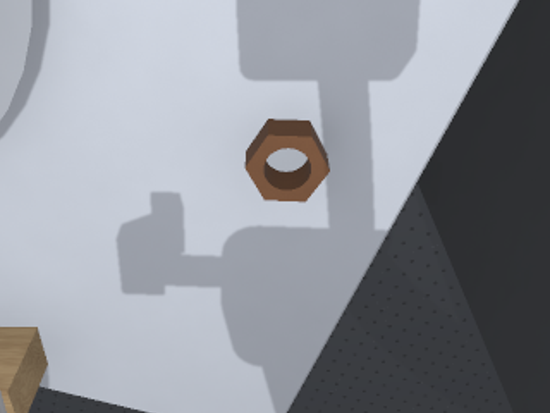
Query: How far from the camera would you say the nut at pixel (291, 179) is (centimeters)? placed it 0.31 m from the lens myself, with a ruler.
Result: 31 cm
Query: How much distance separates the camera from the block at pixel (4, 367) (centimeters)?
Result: 34.9 cm
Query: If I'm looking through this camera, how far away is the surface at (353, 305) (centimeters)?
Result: 162.7 cm
